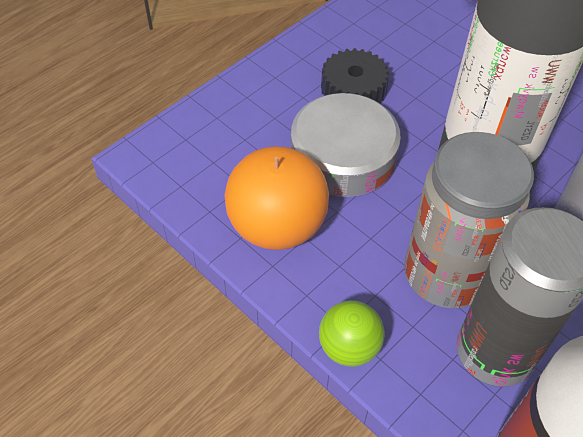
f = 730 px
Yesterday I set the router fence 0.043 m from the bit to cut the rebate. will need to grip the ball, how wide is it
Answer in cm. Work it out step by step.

Distance from the camera ≈ 46.5 cm
Opposite edges: (319, 333), (384, 333)
Apparent span = 384 − 319 = 65 px
Real span = distance from the camera × apparent span / focal length = 46.5 × 65 / 730 = 4.1 cm
